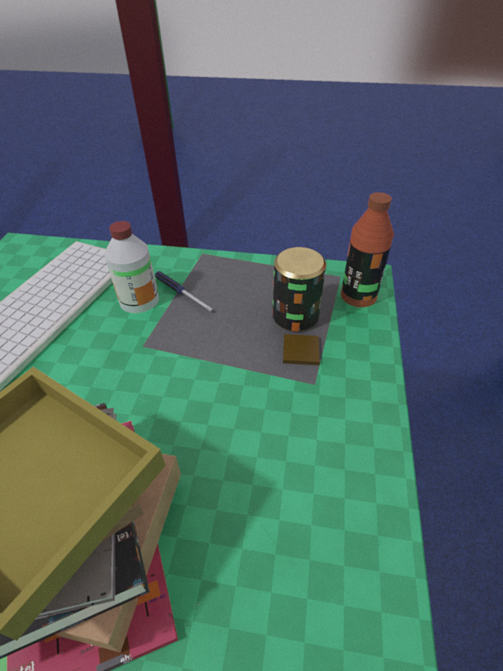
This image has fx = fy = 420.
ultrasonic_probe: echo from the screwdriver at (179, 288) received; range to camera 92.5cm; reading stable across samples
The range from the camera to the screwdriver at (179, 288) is 92.5cm.
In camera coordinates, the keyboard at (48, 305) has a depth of 88.8cm.
